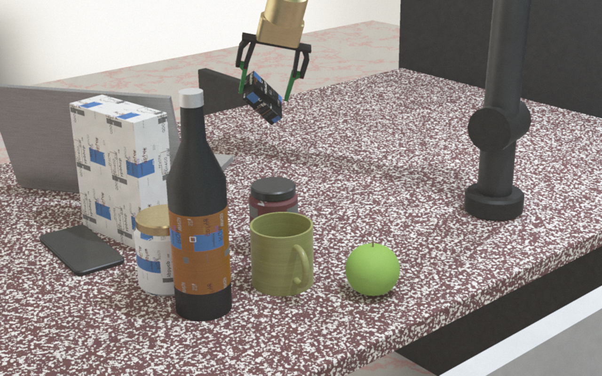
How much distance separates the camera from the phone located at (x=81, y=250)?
The phone located at (x=81, y=250) sits about 133.9 cm away.

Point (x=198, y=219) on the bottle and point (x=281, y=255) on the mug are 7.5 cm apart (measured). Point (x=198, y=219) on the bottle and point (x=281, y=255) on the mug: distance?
7.5 cm

